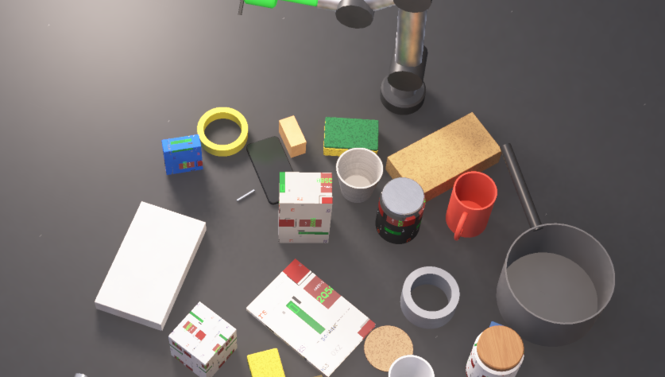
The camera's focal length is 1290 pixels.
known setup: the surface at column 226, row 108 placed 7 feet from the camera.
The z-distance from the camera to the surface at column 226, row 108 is 7 feet.
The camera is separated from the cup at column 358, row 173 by 7 feet.
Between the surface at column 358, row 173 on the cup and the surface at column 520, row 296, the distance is 1 foot.
